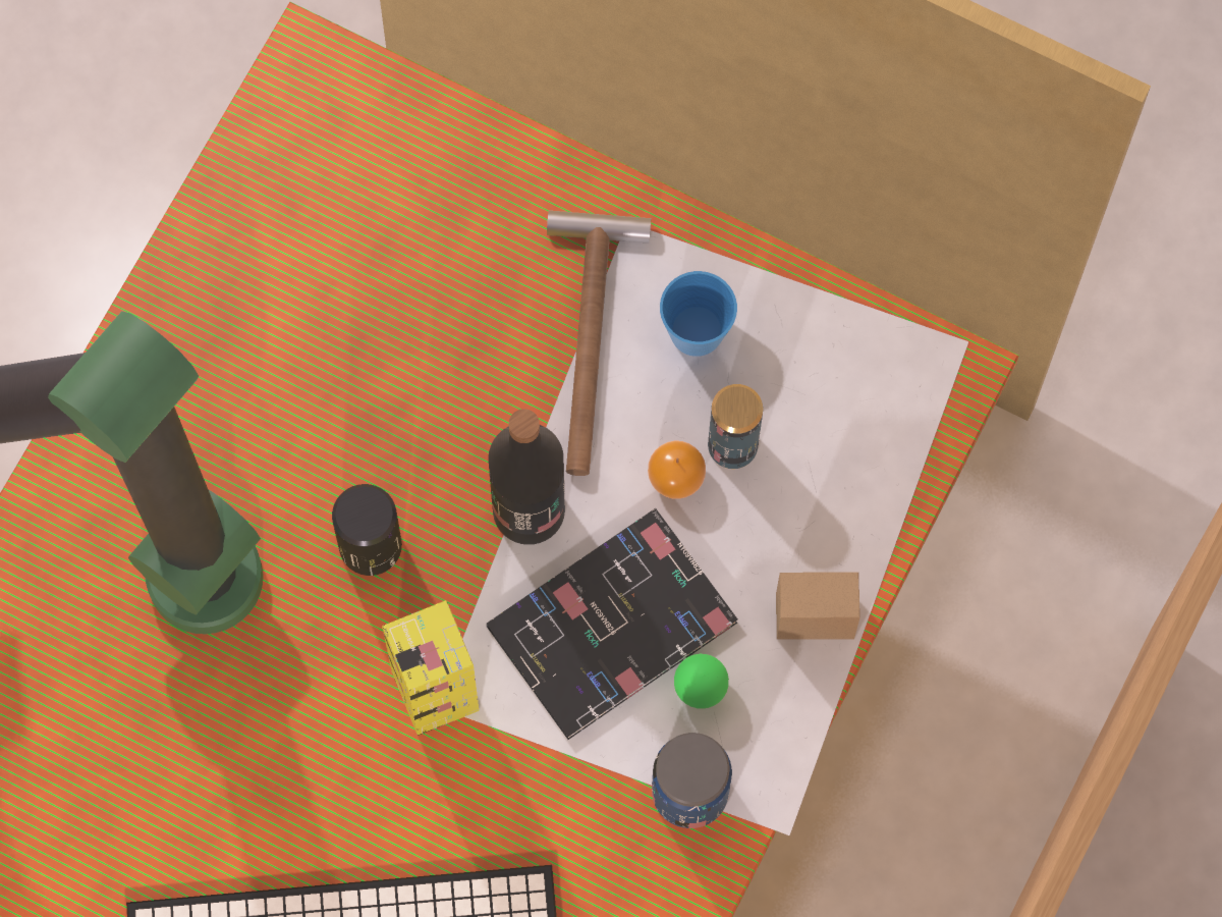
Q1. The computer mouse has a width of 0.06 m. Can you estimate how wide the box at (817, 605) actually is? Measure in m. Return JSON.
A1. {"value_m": 0.08}

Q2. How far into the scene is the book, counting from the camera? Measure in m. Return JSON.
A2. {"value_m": 3.97}

